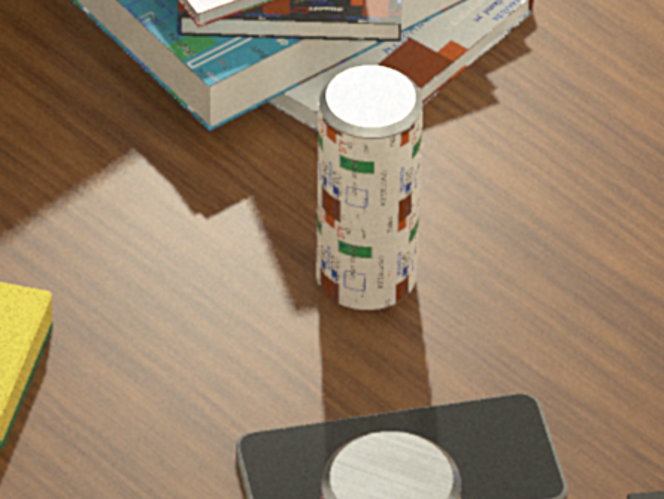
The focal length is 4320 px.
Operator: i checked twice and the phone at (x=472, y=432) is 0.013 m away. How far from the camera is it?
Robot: I think there's been a mix-up: it looks like 2.21 m, not 0.013 m.
